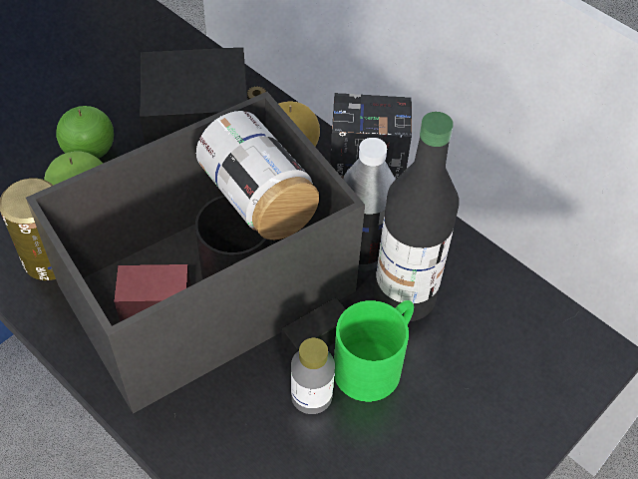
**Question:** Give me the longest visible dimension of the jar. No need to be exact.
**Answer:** 15 centimetres

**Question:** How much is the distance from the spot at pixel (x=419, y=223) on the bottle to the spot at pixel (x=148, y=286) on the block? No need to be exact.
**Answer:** 33 centimetres

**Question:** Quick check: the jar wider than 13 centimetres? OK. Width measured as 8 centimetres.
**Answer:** no

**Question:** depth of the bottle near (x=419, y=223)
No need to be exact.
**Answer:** 92 centimetres

